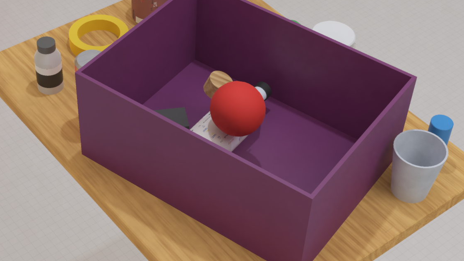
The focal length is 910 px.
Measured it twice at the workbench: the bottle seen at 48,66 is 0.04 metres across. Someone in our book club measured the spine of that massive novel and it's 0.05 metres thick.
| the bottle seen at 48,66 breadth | 0.04 metres |
